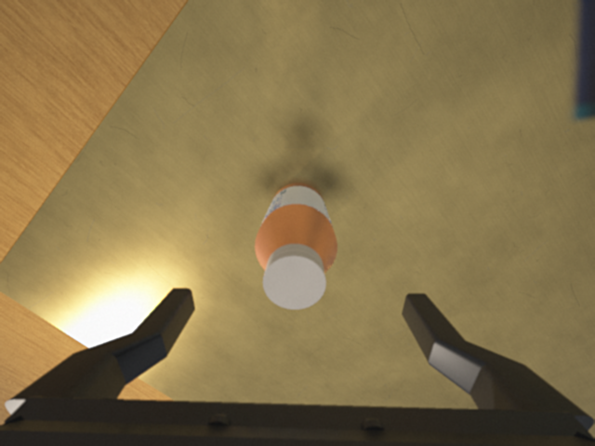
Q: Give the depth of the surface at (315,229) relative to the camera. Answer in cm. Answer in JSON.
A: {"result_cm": 12.9}
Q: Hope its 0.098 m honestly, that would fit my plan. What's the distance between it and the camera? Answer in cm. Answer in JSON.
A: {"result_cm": 12.9}
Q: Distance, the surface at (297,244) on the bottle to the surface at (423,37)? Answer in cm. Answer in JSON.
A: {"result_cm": 18.8}
